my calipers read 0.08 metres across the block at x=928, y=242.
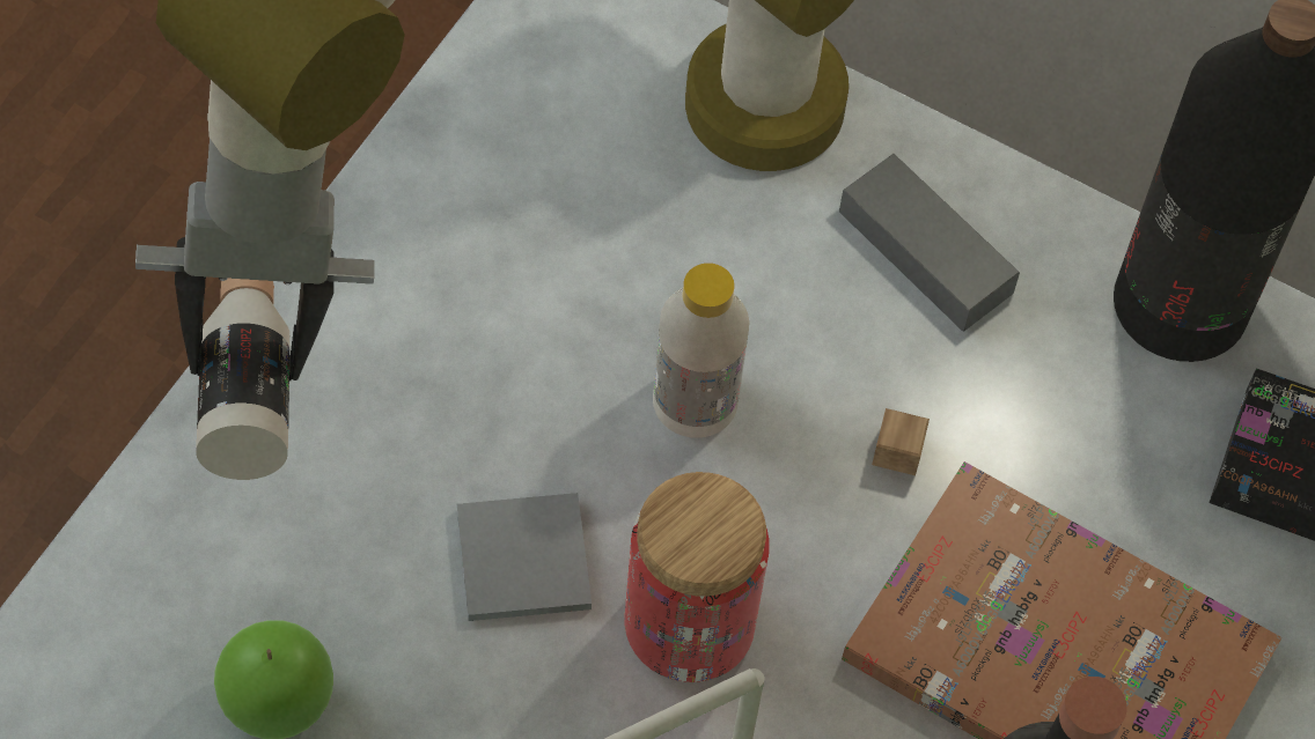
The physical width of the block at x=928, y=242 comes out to 0.08 metres.
